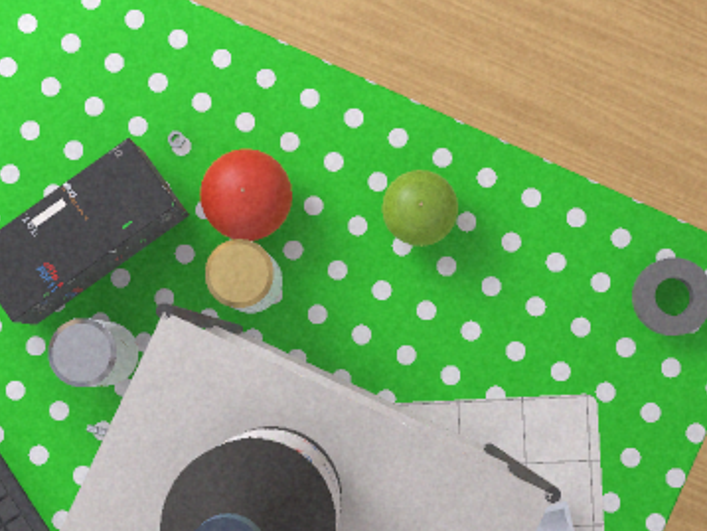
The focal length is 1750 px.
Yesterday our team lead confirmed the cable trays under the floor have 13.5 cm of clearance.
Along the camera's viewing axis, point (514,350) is 147 cm out.
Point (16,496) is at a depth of 145.4 cm.
